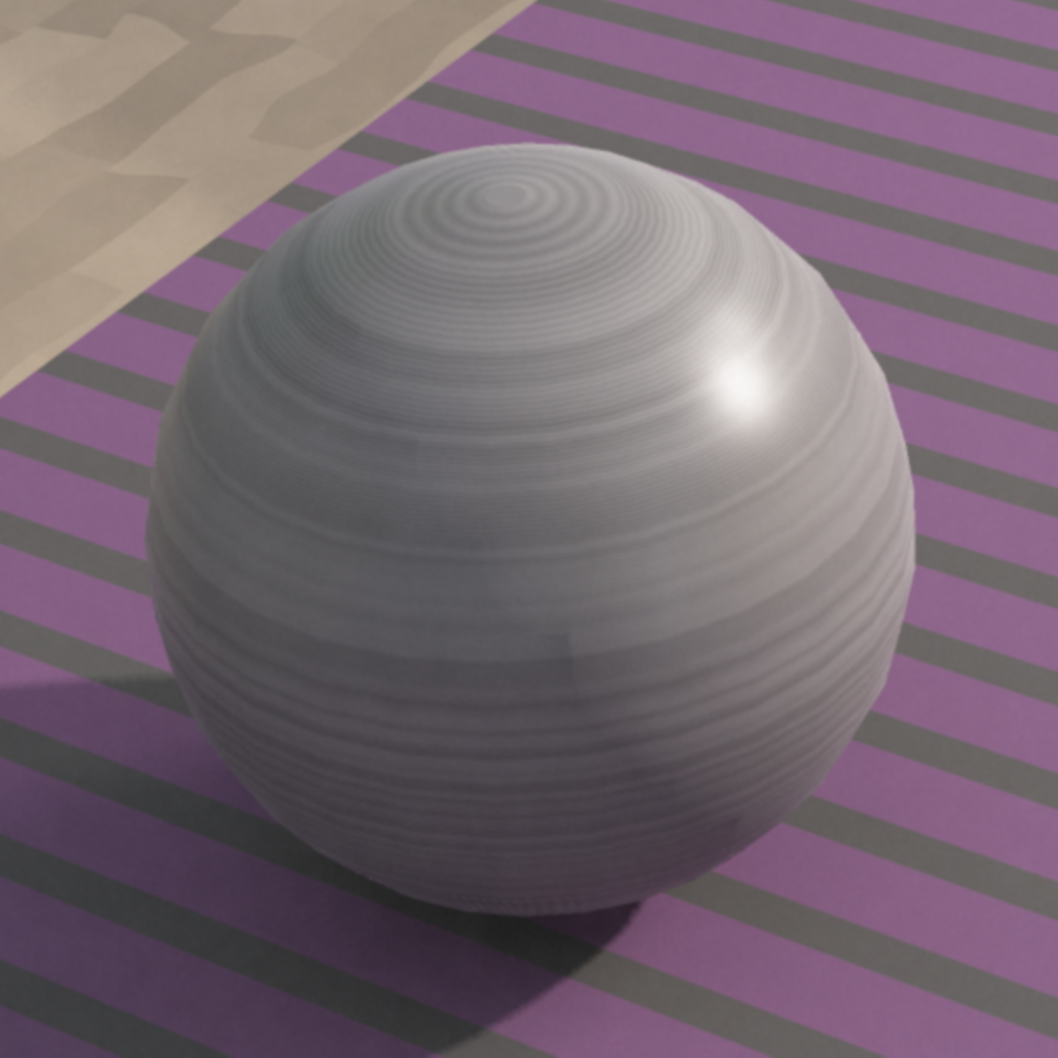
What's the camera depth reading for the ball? Roughly 330 mm.
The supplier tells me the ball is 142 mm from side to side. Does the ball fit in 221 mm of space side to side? yes
